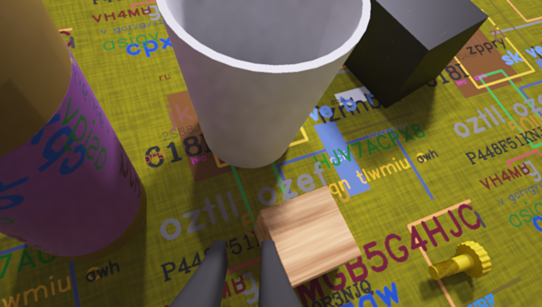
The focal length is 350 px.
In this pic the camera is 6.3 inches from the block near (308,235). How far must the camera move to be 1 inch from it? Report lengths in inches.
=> 5.3 inches
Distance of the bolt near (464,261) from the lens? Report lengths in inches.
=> 7.4 inches
